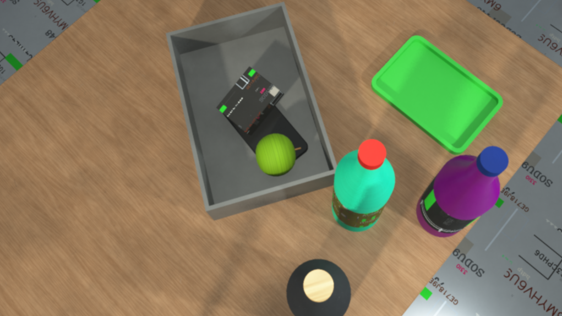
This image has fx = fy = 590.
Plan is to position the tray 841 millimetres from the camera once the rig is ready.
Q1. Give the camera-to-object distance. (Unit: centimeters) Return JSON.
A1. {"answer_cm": 98.3}

